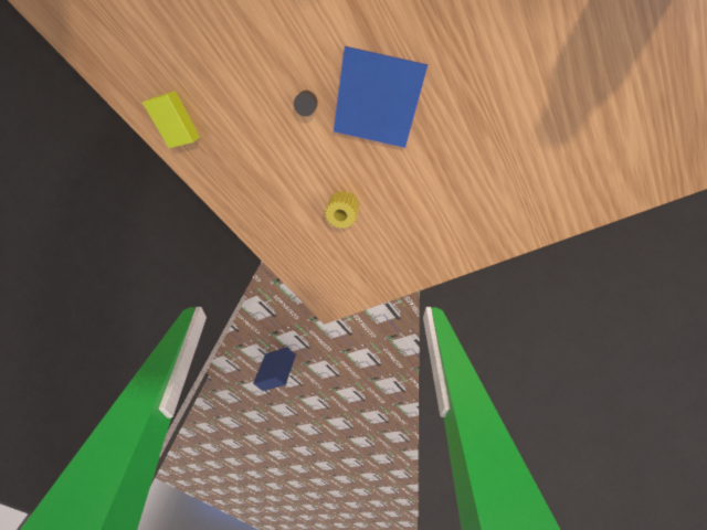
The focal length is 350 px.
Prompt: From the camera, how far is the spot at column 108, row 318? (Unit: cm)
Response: 53.7 centimetres

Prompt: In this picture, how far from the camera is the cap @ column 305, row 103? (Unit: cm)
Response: 29.3 centimetres

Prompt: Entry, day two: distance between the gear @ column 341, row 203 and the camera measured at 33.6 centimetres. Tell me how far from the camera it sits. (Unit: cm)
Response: 33.6 centimetres

